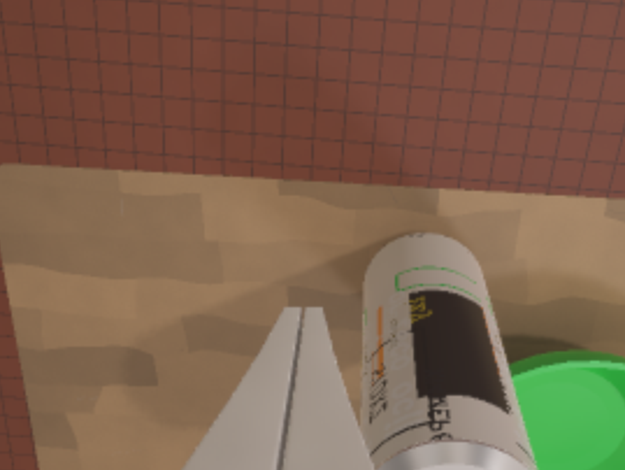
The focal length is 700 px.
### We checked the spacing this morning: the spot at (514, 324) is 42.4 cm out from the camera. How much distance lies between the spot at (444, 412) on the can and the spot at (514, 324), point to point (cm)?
It comes to 18 cm.

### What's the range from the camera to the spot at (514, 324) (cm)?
The camera is 42.4 cm from the spot at (514, 324).

